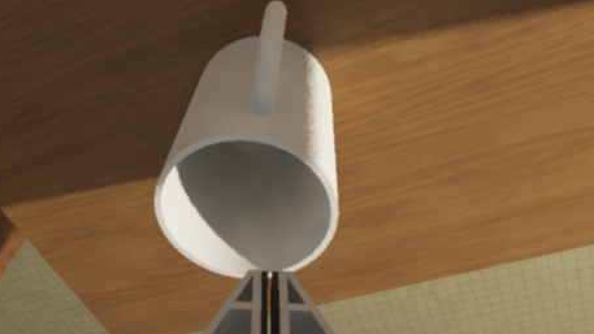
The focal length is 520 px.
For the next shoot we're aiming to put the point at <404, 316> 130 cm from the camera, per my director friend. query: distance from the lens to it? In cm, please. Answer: Around 172 cm.
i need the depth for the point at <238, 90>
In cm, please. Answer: Maybe 24.4 cm.
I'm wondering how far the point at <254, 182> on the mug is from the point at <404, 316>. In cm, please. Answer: About 152.9 cm, straight-line.
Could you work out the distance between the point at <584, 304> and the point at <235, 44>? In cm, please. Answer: 171.7 cm
